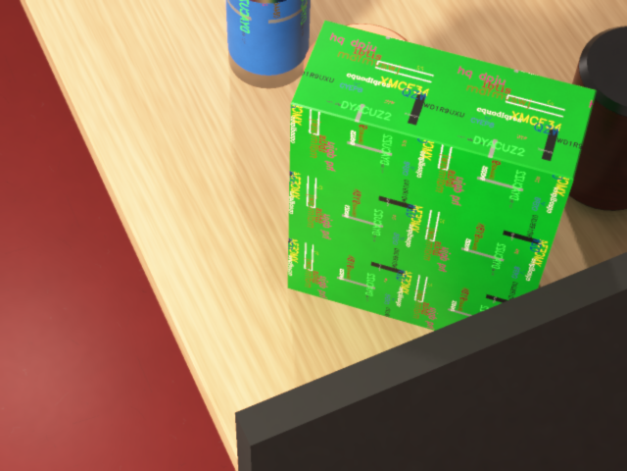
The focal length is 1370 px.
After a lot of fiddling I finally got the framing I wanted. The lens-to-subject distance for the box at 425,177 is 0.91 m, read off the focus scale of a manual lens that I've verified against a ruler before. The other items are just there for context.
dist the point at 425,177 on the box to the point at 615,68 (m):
0.227
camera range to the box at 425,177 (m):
0.91
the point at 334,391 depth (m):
0.872
